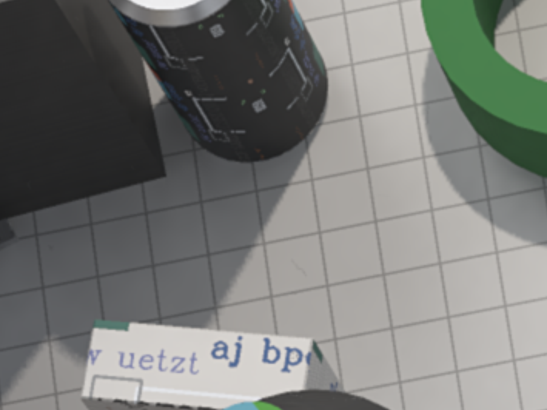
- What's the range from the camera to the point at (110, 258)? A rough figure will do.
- 6 feet
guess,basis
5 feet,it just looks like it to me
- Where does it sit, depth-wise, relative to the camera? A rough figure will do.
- 6 feet
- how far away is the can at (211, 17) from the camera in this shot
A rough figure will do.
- 5 feet
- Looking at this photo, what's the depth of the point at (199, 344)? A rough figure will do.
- 5 feet
